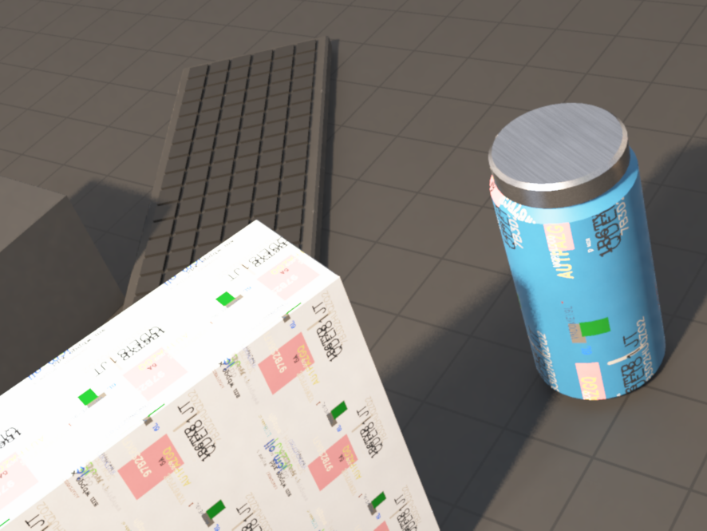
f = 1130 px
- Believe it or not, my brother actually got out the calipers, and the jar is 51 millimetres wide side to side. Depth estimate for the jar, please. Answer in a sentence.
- The camera is 390 millimetres from the jar.
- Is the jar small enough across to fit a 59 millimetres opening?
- Yes.
